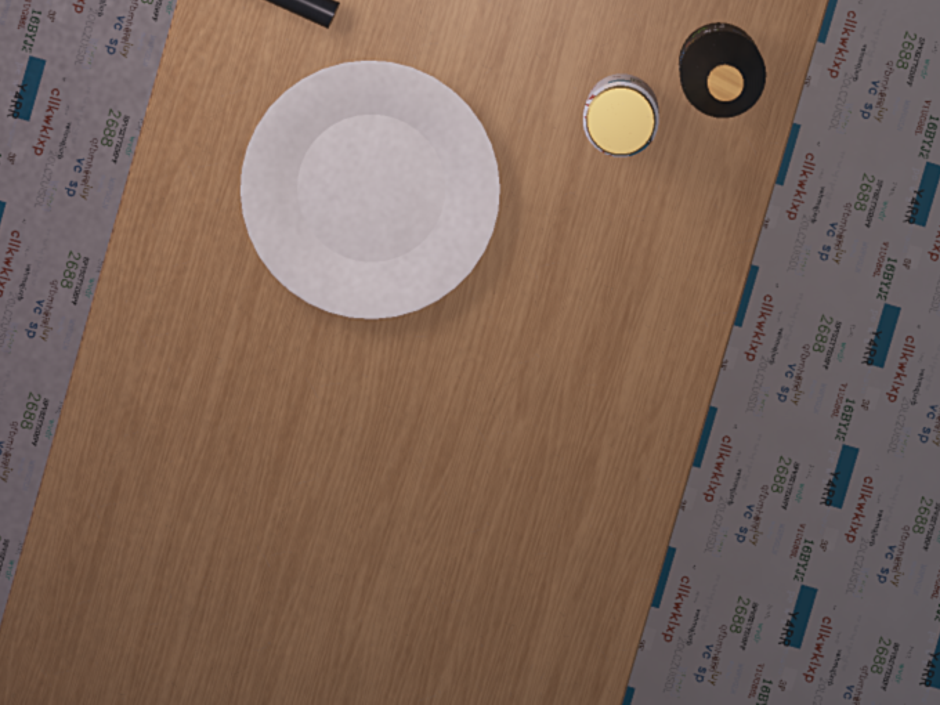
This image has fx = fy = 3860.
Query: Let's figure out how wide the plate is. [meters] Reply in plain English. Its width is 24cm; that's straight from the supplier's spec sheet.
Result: 0.24 metres wide.
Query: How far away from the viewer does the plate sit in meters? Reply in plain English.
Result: 3.61 metres from the camera.
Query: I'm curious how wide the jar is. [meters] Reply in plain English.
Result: 0.07 metres wide.
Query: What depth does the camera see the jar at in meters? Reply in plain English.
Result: The depth is 3.46 metres.
